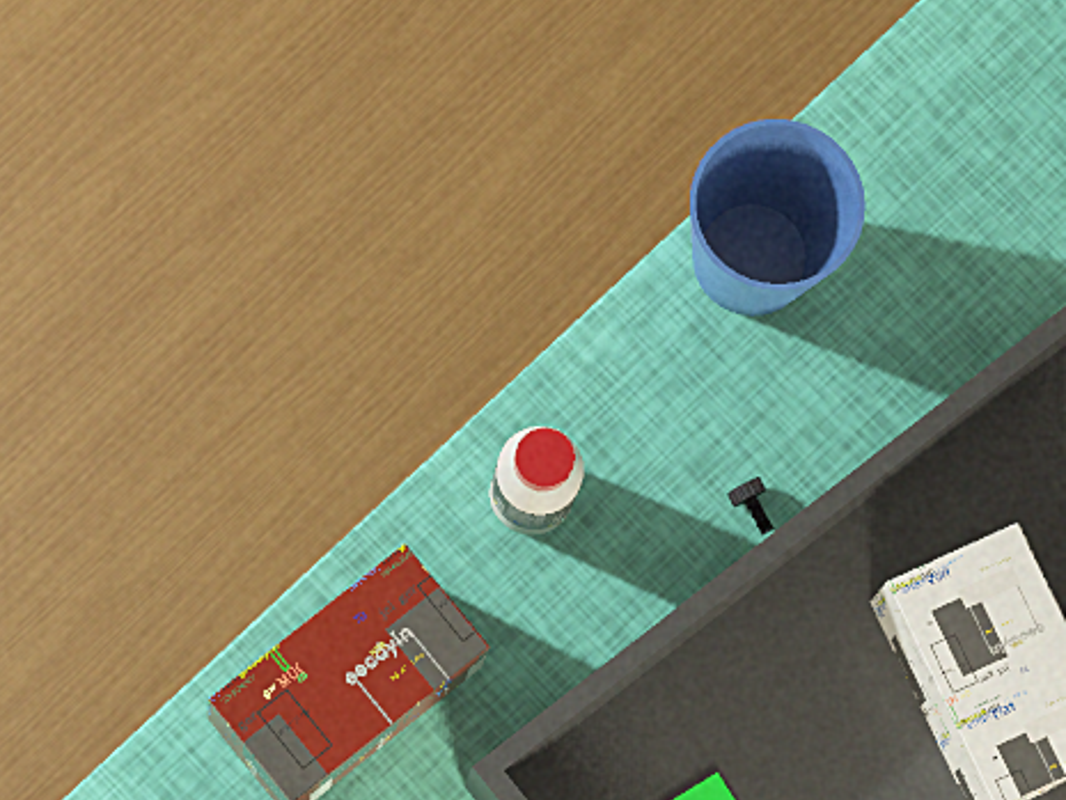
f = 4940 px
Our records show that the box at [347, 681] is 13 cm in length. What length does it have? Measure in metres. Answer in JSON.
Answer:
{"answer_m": 0.13}
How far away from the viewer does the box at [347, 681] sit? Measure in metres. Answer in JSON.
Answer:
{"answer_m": 2.42}
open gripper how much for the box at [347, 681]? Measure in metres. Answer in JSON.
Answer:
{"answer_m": 0.07}
